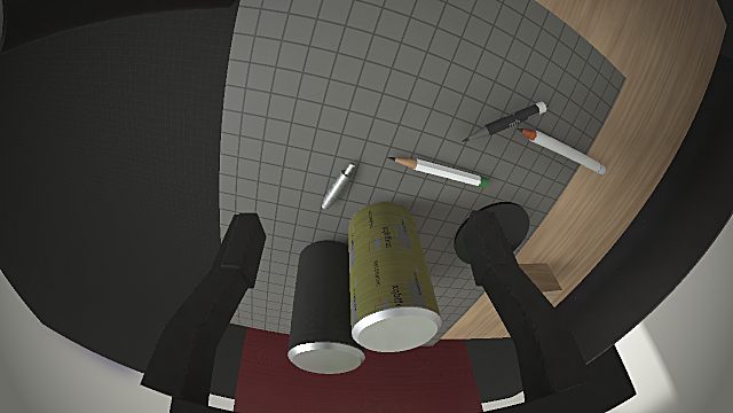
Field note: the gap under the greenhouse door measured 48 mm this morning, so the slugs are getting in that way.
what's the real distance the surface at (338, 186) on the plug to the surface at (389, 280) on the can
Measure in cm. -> 9.4
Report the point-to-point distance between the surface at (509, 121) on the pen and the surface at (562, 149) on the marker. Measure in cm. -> 7.4
